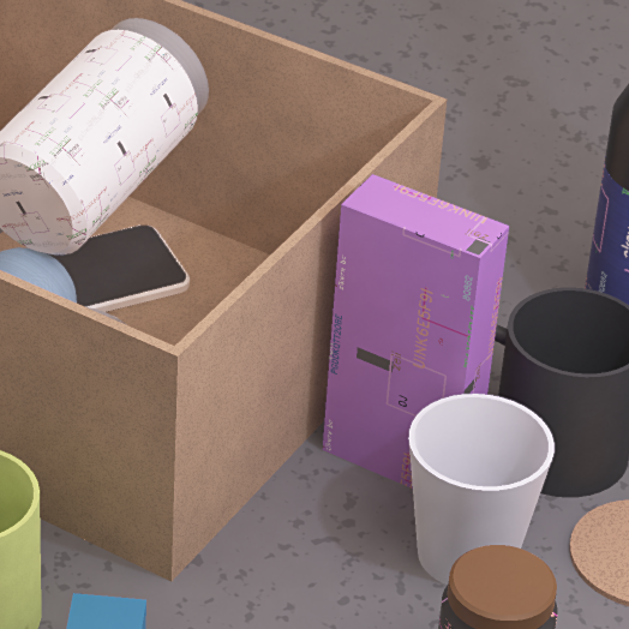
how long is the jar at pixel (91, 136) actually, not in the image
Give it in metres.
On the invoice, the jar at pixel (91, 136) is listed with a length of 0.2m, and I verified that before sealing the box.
0.2m
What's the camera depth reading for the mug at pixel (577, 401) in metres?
1.88m
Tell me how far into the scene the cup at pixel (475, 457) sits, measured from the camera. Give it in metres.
1.88m
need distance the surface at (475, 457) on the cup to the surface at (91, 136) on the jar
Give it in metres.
0.37m
